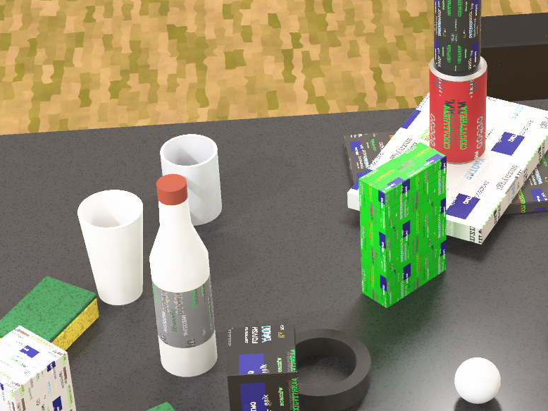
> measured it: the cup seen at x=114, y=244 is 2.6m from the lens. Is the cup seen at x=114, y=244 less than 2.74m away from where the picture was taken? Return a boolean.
true
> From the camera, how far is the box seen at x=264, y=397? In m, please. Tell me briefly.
2.33m.
